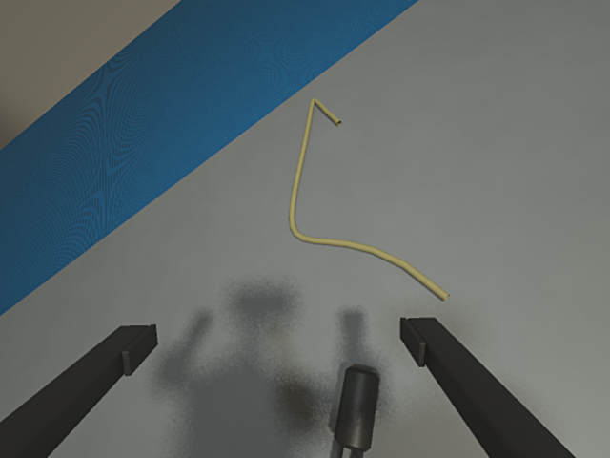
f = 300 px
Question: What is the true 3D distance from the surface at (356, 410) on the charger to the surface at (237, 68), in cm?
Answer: 243

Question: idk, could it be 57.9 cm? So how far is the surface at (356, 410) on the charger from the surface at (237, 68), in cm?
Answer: 243

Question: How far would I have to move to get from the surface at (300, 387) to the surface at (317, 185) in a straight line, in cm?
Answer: 18.8

